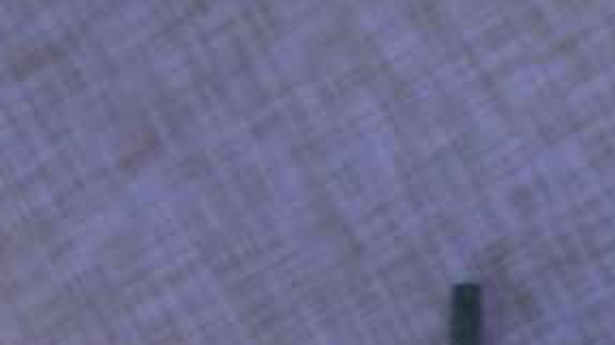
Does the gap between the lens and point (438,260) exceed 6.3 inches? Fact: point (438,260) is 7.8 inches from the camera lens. yes
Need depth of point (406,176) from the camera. around 7.9 inches
